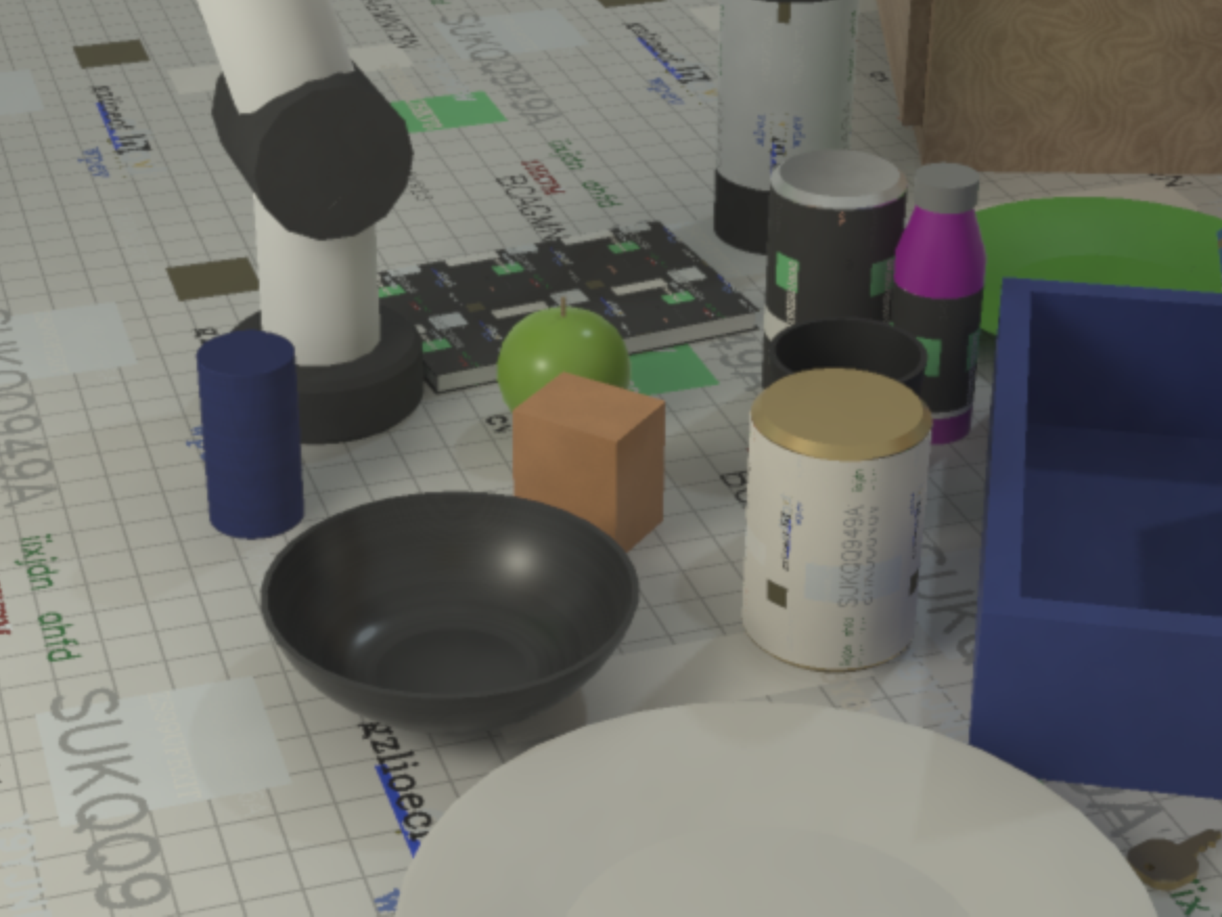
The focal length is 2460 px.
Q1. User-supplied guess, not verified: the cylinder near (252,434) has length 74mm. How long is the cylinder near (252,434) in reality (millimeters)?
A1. 96mm

